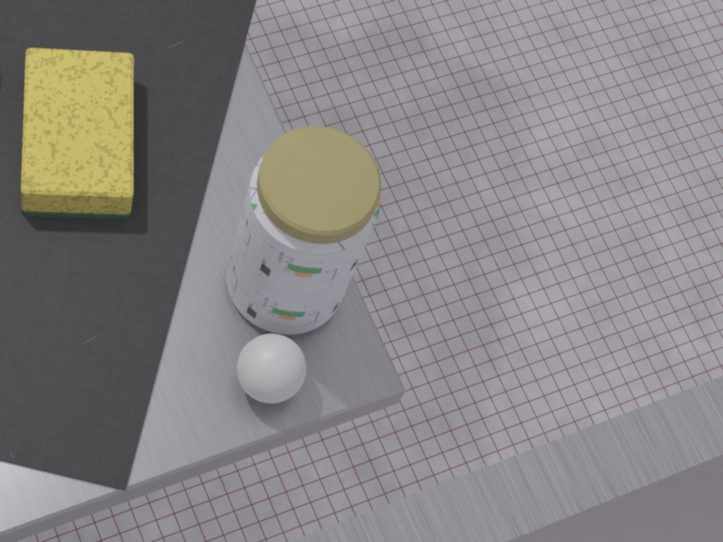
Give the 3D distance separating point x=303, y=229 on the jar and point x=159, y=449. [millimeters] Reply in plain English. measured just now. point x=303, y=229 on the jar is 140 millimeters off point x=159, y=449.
140 millimeters, going by the figure you gave.
